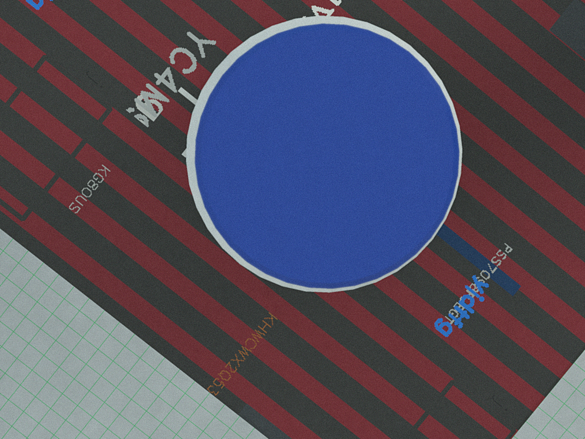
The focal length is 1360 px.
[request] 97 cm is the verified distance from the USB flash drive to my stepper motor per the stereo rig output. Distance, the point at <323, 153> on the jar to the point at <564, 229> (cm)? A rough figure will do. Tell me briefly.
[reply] From the point at <323, 153> on the jar to the point at <564, 229> it is 18 cm.
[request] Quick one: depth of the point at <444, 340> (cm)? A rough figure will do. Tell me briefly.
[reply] The range from the camera to the point at <444, 340> is 56 cm.
